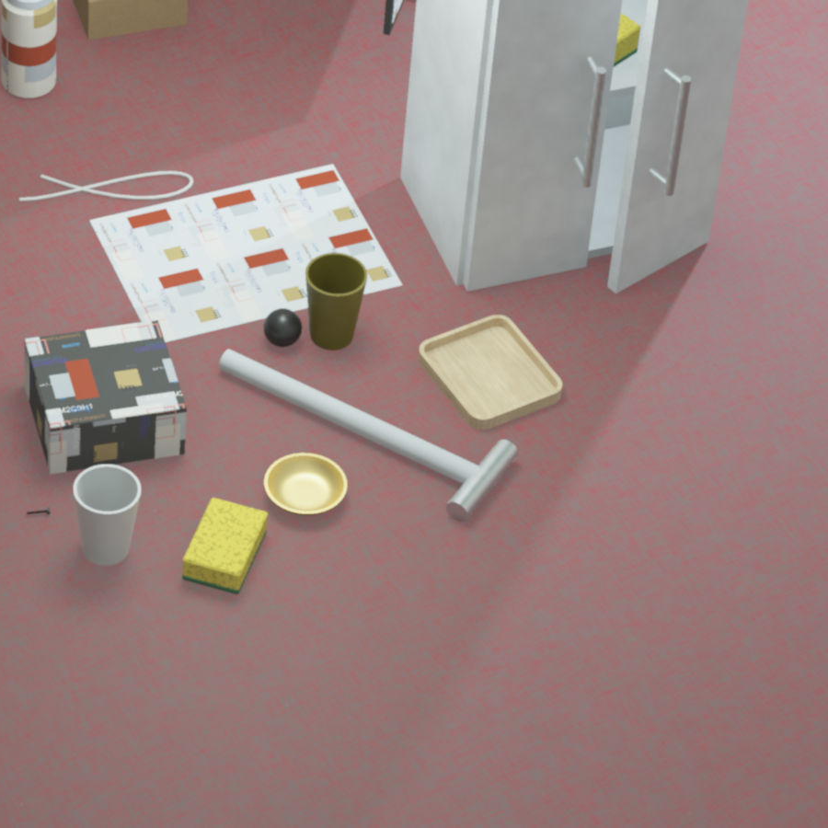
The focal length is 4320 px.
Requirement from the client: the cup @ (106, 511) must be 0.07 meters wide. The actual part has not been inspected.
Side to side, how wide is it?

About 0.06 meters

